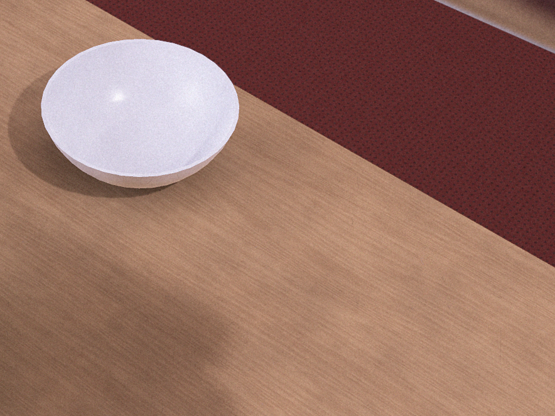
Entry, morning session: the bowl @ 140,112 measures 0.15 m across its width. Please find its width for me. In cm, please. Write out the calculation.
Actual size ≈ 15.0 cm (given)
Answer: 15.0 cm
